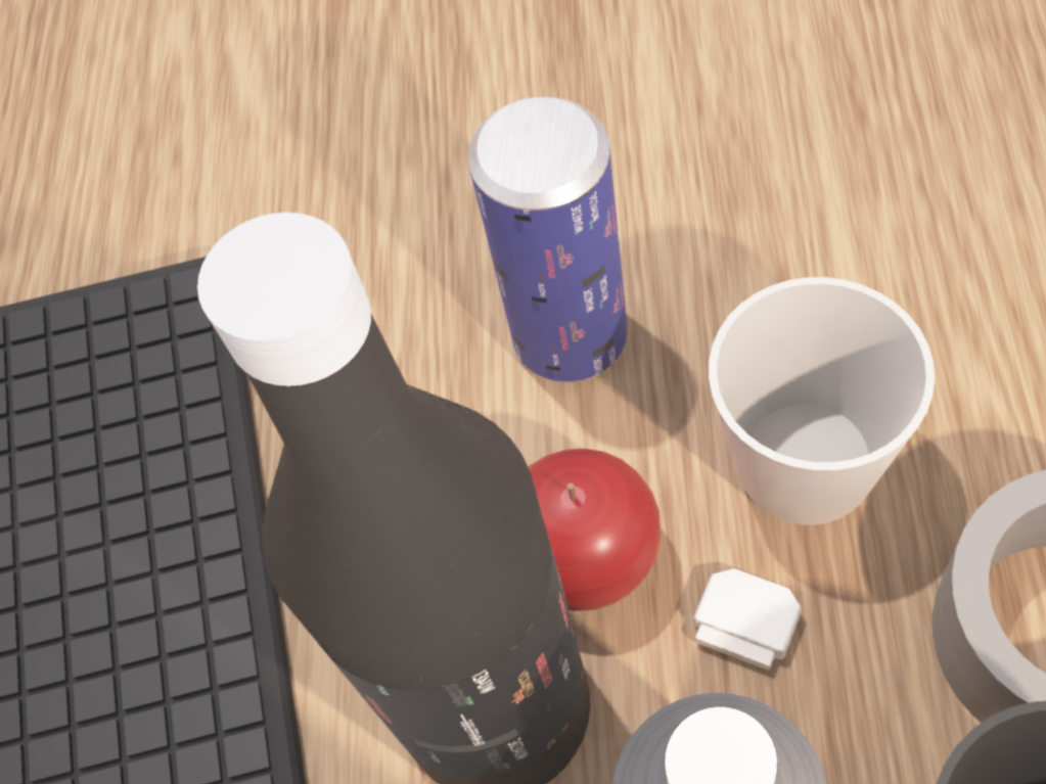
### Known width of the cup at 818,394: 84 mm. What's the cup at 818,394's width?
84 mm wide.

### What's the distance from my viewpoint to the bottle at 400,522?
309 mm from the camera.

